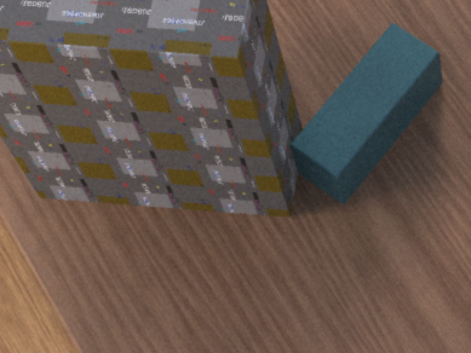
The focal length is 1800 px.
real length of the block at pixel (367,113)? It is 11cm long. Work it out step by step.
Physical span = 11.0 cm (given)
No estimate is needed, so the answer is 11.0 cm.
